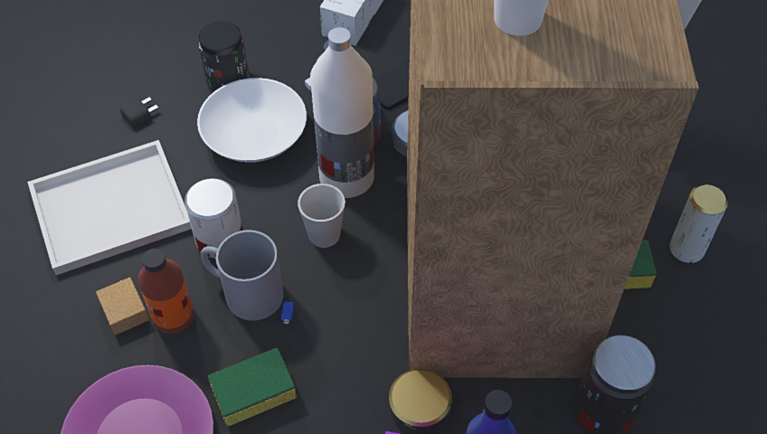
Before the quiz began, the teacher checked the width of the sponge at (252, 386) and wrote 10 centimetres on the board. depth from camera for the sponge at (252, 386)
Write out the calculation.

Actual span ≈ 10.0 cm (from the question)
Opposite edges: (217, 400), (287, 372)
Span in the image = sqrt((287 - 217)^2 + (400 - 372)^2) = 75 px
Focal length ≈ 1000 px
Depth = focal length * actual span / span in the image = 1000 * 10.0 / 75 = 133.3 cm
